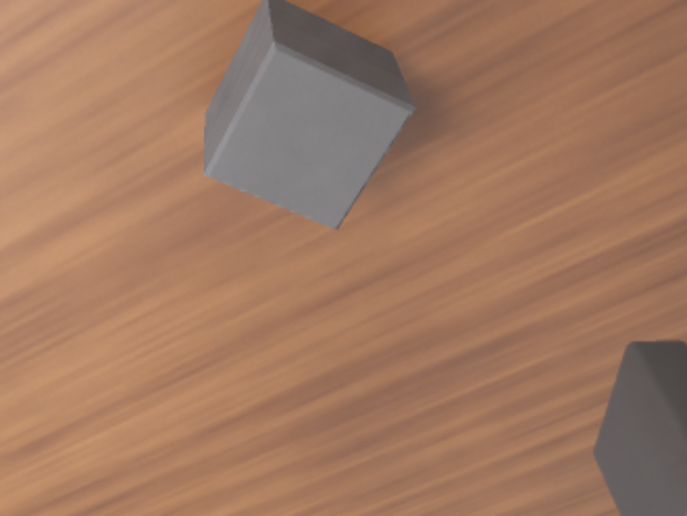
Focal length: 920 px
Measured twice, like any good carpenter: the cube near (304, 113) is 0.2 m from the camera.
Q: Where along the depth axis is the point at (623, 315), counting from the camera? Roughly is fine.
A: Approximately 0.29 m.
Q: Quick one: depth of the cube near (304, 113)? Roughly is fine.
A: 0.2 m.
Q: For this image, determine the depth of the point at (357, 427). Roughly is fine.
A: Approximately 0.3 m.
